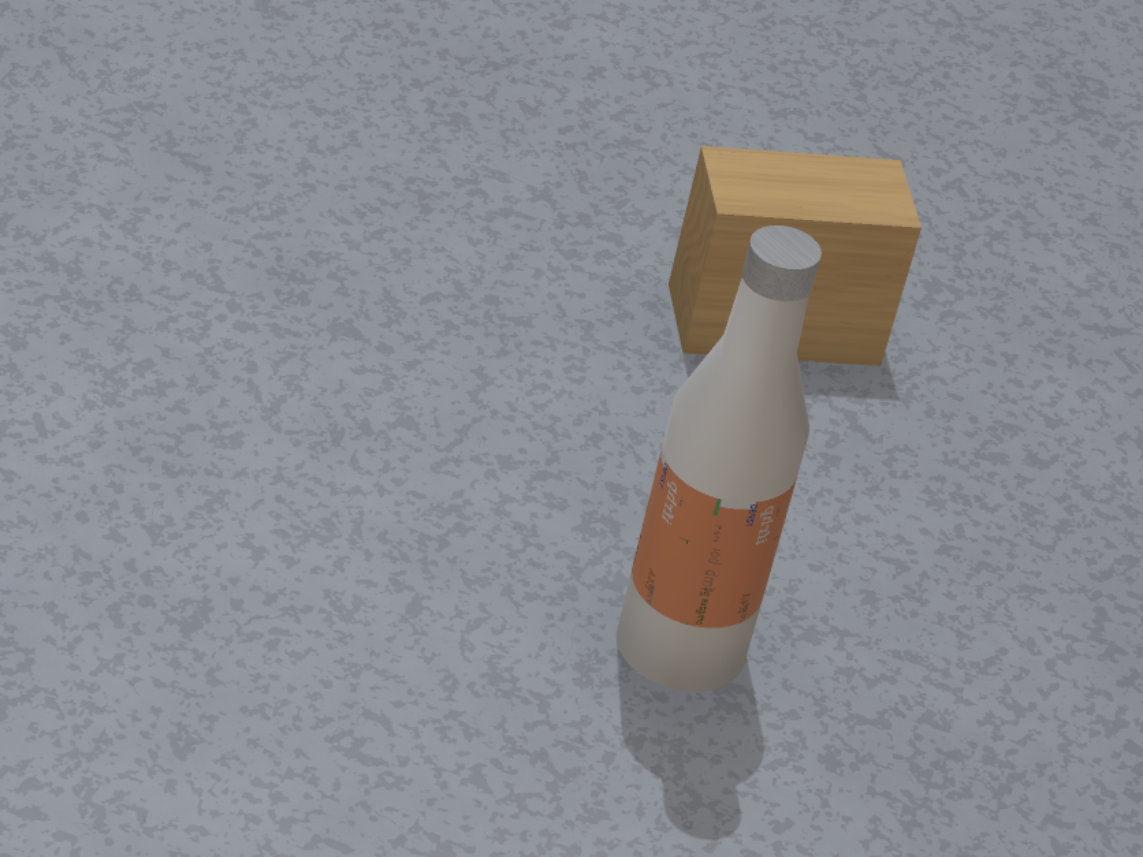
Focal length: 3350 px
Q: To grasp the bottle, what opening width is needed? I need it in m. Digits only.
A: 0.06
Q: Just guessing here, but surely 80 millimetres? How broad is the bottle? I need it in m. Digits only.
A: 0.06
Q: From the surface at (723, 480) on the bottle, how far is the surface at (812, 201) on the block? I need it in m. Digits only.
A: 0.28
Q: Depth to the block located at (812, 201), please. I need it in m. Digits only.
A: 1.67
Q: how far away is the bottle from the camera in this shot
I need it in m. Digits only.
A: 1.44
